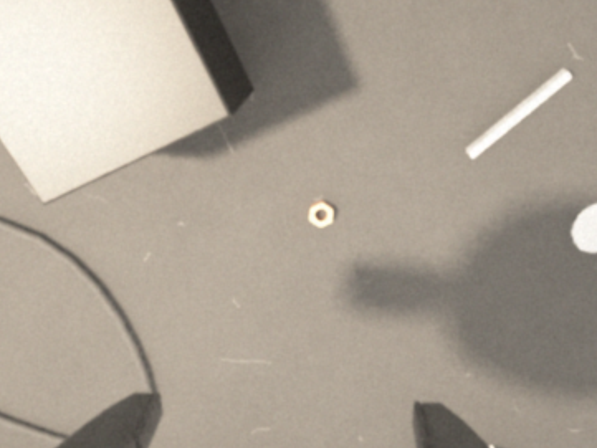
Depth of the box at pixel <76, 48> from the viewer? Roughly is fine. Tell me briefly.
It's 6 inches away.
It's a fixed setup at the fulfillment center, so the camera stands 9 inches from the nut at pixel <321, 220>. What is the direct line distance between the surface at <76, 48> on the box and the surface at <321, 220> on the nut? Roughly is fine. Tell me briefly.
I get 5 inches.
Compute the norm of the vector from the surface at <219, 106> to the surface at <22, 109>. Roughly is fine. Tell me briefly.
2 inches
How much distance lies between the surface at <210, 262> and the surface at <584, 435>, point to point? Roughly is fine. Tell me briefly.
I get 8 inches.
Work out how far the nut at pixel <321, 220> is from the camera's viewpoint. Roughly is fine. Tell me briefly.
It's 9 inches away.
